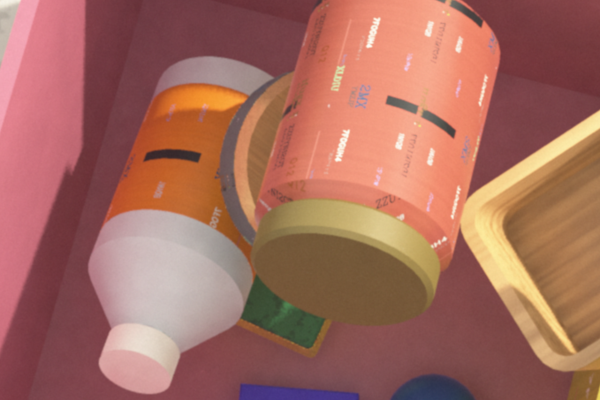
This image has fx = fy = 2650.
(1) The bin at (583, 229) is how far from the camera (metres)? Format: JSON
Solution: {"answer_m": 1.075}
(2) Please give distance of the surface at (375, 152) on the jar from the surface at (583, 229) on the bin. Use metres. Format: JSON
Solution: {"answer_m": 0.151}
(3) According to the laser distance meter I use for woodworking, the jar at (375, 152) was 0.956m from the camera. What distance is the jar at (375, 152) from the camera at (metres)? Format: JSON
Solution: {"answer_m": 0.956}
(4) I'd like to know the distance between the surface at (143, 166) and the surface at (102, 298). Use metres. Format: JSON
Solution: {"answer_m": 0.057}
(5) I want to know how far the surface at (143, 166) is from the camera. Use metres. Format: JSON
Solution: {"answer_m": 1.089}
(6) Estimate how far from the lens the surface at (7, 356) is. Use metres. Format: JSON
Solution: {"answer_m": 1.111}
